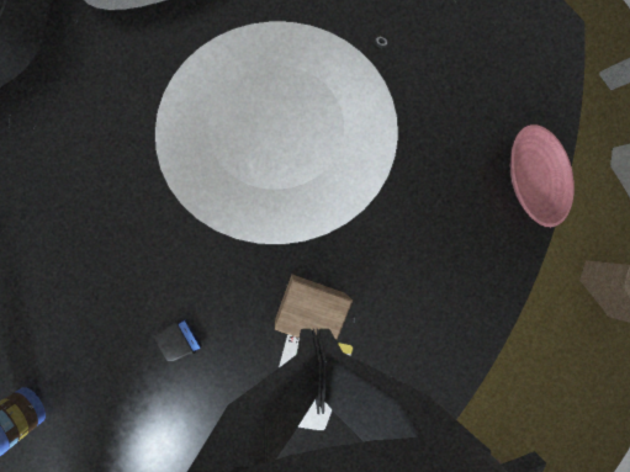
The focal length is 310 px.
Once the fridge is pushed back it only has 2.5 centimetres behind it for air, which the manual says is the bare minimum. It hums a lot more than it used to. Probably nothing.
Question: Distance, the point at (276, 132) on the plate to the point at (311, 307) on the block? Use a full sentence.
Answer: As the crow flies, the point at (276, 132) on the plate to the point at (311, 307) on the block is 13.3 centimetres.

